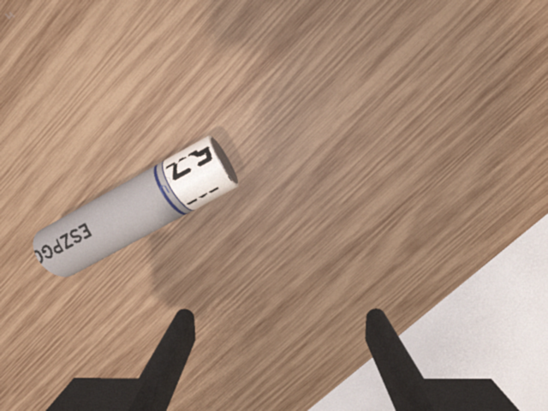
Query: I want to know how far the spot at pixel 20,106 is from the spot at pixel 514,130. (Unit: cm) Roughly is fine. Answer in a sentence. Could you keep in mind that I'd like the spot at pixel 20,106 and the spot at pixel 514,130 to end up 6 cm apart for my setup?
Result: The Euclidean distance from the spot at pixel 20,106 to the spot at pixel 514,130 measures 17 cm.
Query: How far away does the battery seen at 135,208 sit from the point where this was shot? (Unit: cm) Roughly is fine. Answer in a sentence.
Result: The distance between the lens and the battery seen at 135,208 is 10 cm.
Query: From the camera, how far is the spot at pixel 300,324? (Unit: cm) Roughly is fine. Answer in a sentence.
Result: The camera is separated from the spot at pixel 300,324 by 12 cm.
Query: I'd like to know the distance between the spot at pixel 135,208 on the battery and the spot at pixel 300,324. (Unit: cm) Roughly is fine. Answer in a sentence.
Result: The straight-line distance between the spot at pixel 135,208 on the battery and the spot at pixel 300,324 is 7 cm.
